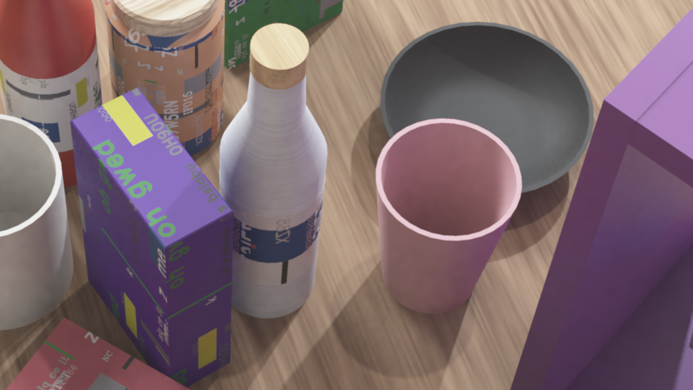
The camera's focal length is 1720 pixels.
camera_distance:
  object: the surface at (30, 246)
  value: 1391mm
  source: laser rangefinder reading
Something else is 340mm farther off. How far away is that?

1731mm

